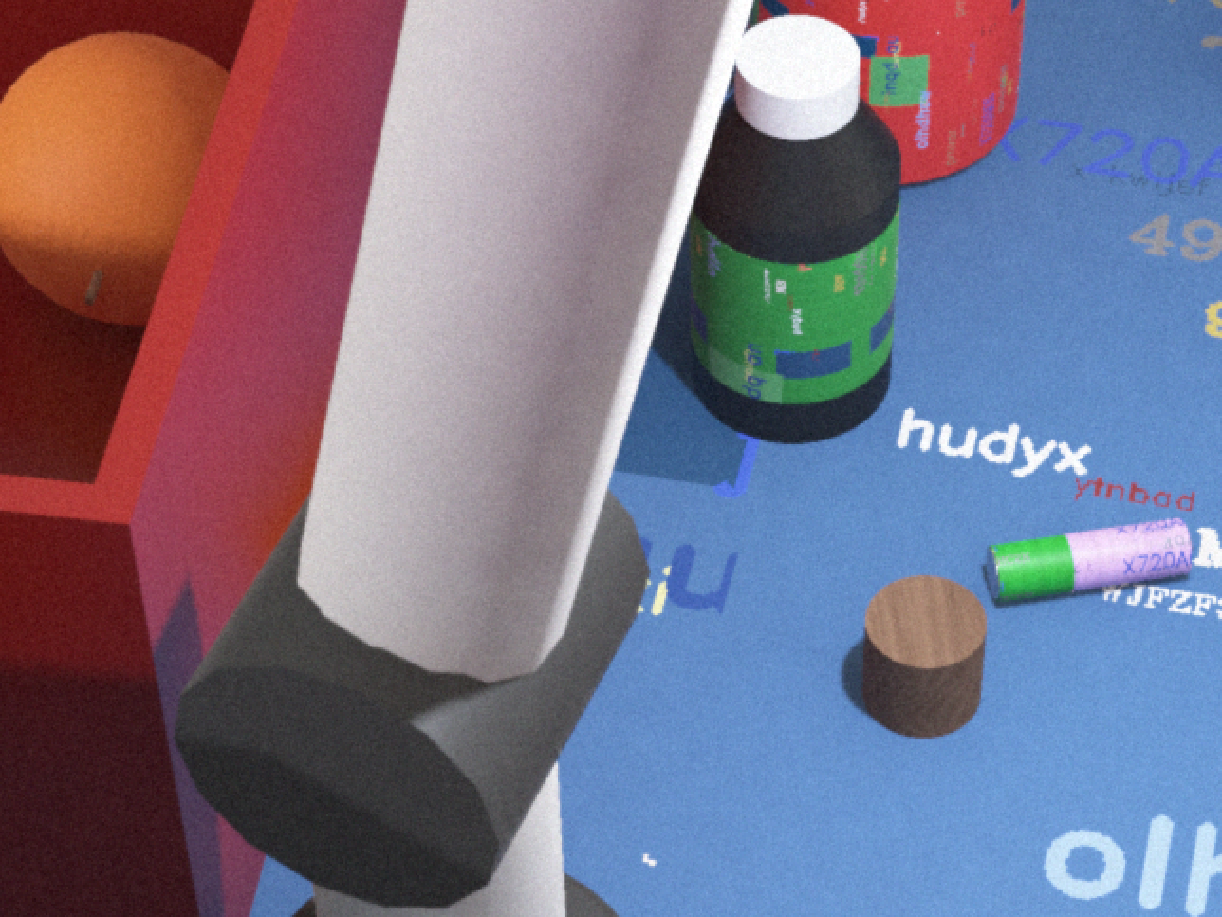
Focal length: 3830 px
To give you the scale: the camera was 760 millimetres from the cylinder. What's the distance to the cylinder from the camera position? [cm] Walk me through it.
Depth ≈ 76.0 cm (your figure)
There's nothing to calculate: the depth is 76.0 cm.
